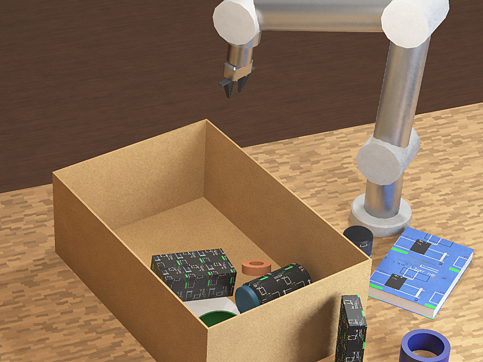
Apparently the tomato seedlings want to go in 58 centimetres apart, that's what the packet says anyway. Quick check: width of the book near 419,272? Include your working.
Depth ≈ 331.4 cm
Edge pixels: (383, 259), (455, 285)
Span in pixels = √((455 - 383)² + (285 - 259)²) = 77 px
Focal length ≈ 1500 px
Physical span = depth · span in pixels / focal length = 331.4 · 77 / 1500 = 17.0 cm
